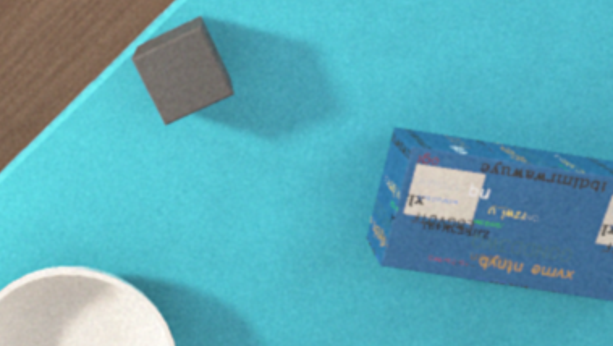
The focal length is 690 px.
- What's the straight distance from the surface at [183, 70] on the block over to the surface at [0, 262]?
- About 167mm
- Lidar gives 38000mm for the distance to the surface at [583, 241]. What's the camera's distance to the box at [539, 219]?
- About 381mm
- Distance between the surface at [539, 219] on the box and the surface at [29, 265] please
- About 276mm
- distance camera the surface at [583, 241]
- Roughly 389mm. The 38000mm figure must have the wrong number or unit.
